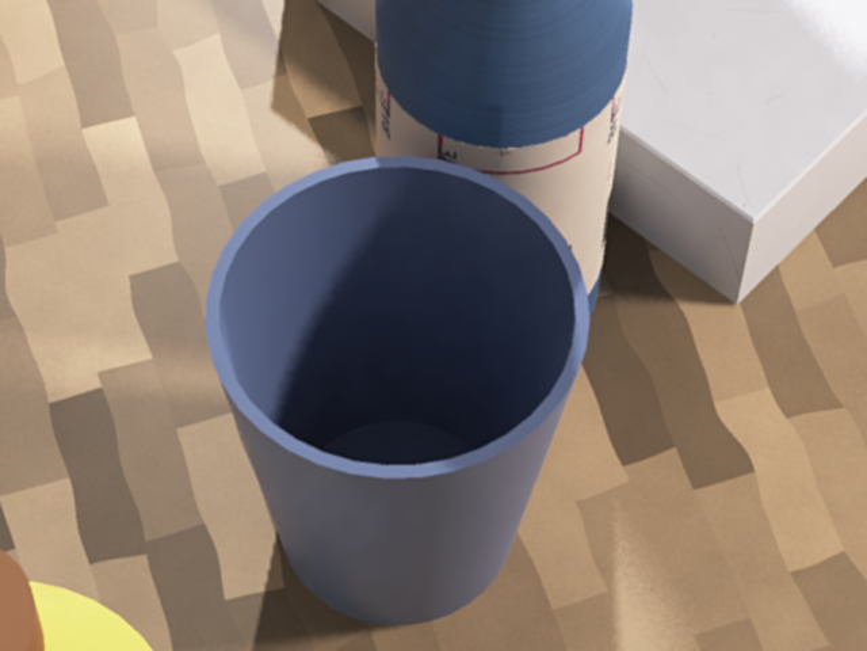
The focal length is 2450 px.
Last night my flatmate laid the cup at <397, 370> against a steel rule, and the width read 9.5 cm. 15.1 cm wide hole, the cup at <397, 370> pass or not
Yes.

